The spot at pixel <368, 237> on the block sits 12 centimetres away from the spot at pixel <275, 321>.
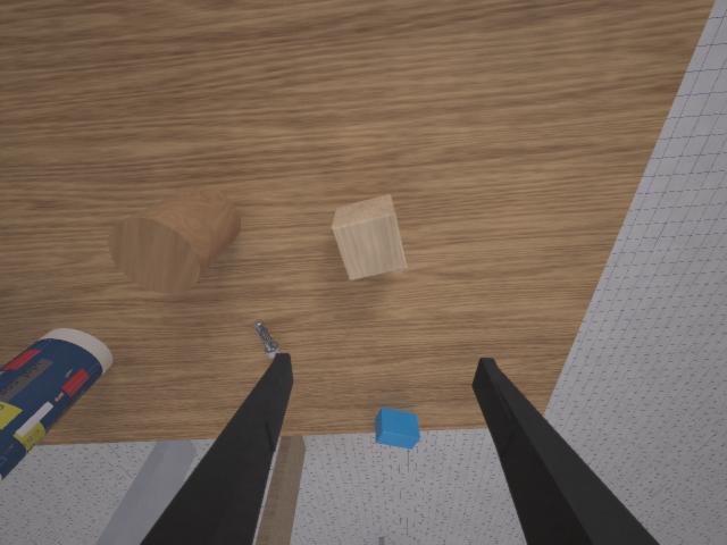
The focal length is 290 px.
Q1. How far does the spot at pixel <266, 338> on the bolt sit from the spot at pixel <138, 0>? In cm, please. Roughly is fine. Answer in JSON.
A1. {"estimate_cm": 20}

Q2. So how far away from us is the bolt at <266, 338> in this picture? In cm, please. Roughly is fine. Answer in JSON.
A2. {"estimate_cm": 23}

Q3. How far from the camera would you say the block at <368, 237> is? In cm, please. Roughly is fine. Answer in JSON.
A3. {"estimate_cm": 15}

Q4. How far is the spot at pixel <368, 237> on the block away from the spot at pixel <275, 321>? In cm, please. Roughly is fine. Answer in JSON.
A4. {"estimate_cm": 12}

